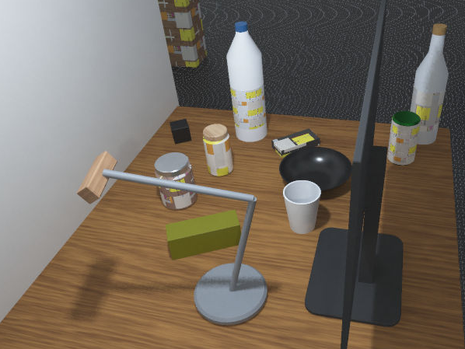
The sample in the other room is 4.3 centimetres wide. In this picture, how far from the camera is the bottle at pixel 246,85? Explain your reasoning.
Physical size ≈ 8.3 cm
Edges: (230, 83), (262, 80)
Size in the image = √((262 − 230)² + (83 − 80)²) = 32 px
Focal length ≈ 460 px
Distance from the camera = focal length × physical size ÷ size in the image = 460 × 8.3 ÷ 32 = 119.3 cm
